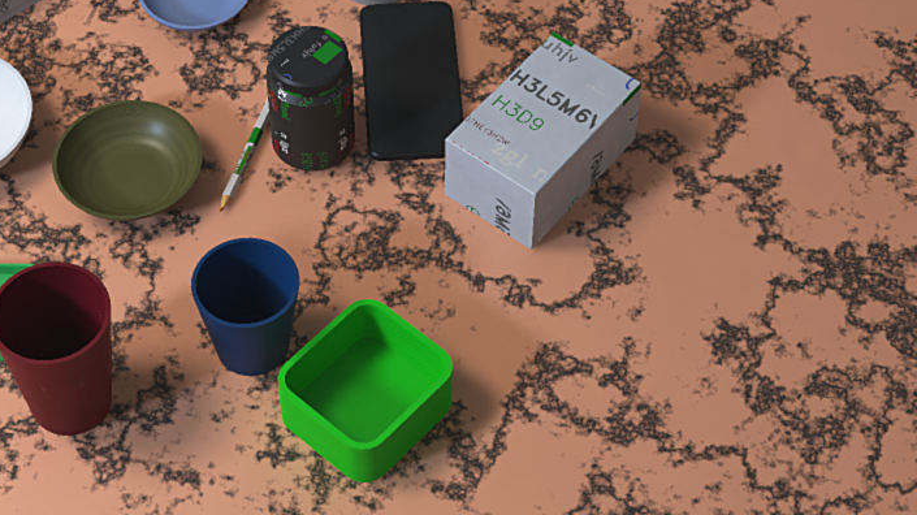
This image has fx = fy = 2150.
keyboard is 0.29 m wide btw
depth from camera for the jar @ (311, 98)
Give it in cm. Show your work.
Real size ≈ 5.9 cm
Endpoints: (268, 102), (352, 95)
Size in the image = √((352 − 268)² + (102 − 95)²) = 84 px
Distance from the camera = focal length × real size ÷ size in the image = 2150 × 5.9 ÷ 84 = 151.0 cm
